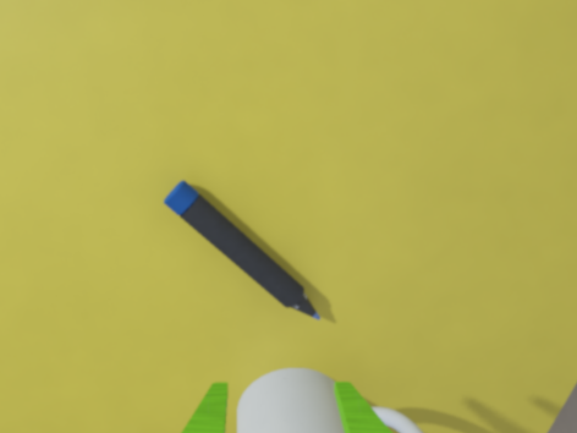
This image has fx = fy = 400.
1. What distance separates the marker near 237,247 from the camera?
about 0.208 metres
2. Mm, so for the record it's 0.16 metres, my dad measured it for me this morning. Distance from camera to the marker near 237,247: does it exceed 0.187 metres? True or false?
false
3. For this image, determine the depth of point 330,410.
about 0.178 metres
